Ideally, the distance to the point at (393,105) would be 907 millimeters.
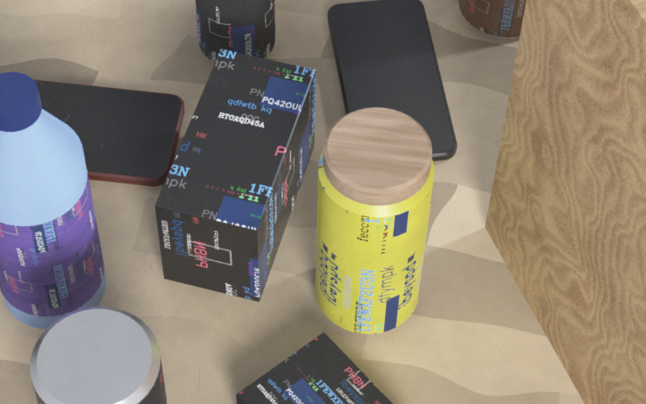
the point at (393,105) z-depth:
1015 millimeters
